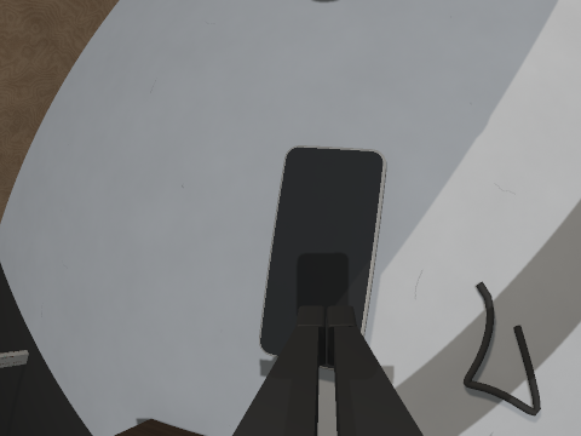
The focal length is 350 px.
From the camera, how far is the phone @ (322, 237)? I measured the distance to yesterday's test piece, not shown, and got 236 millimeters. About 233 millimeters
